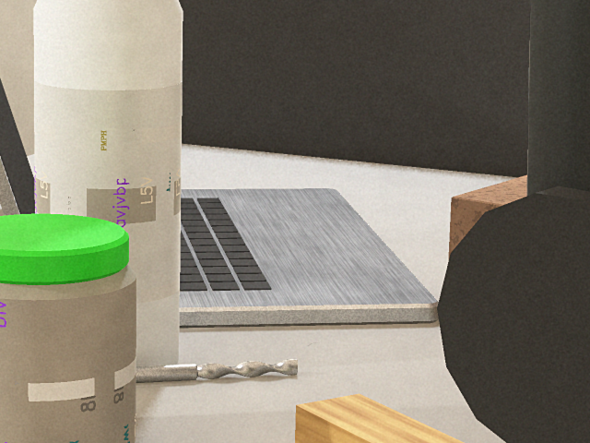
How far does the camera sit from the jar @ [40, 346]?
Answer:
approx. 77.4 centimeters
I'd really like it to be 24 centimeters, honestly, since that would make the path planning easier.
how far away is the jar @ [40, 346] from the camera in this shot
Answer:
approx. 77.4 centimeters
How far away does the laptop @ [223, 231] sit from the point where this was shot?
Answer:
approx. 122.5 centimeters
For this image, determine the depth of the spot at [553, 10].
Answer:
approx. 63.7 centimeters
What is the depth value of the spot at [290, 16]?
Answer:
approx. 155.9 centimeters
